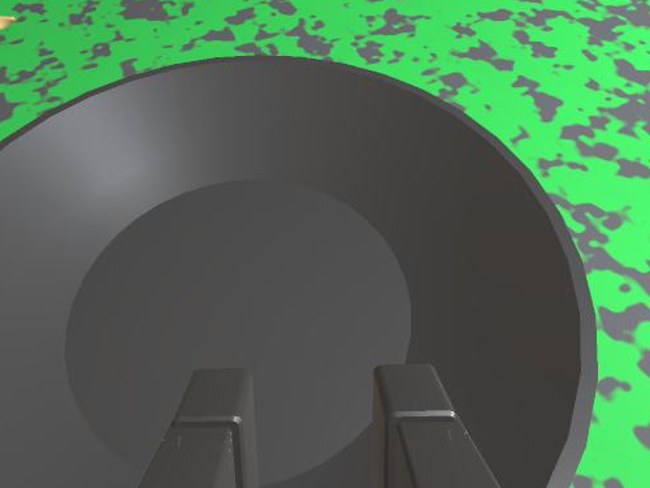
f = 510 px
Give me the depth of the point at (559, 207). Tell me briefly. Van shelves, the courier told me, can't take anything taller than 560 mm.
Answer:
It's roughly 154 mm from the lens.
